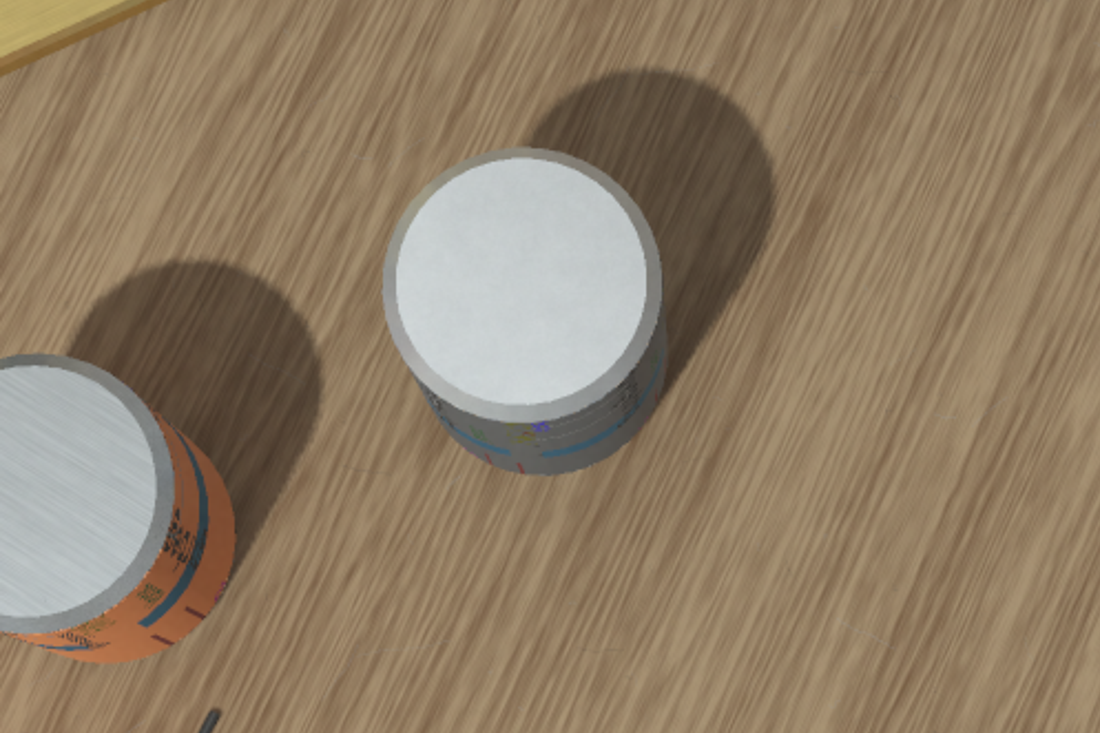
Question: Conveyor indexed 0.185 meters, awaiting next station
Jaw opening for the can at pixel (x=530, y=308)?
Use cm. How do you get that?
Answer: Distance from the camera ≈ 78.1 cm
Edges: (387, 322), (663, 302)
Span in the image = √((663 − 387)² + (322 − 302)²) = 277 px
Focal length ≈ 2970 px
Real span = distance from the camera × span in the image / focal length = 78.1 × 277 / 2970 = 7.3 cm
